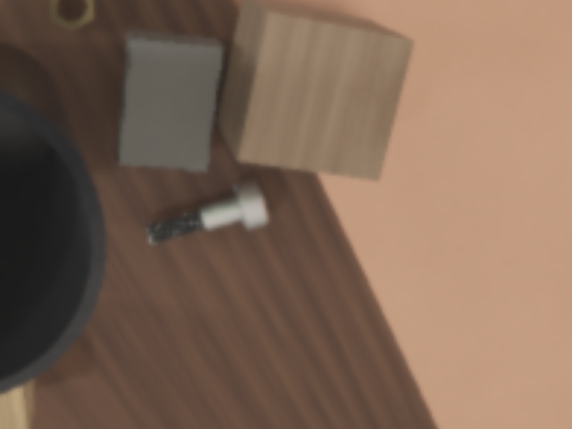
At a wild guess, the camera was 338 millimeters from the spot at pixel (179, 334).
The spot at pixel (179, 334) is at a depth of 306 millimeters.
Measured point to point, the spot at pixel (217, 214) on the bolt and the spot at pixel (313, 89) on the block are 58 millimeters apart.
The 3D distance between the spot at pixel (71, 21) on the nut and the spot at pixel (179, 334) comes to 110 millimeters.
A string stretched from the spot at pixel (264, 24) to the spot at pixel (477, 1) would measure 86 millimeters.
